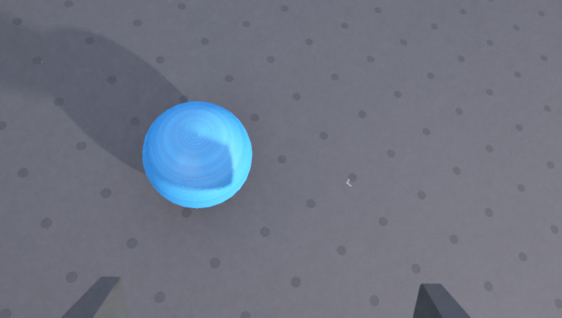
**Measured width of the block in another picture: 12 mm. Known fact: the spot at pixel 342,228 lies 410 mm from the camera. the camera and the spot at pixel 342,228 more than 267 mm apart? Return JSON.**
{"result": true}

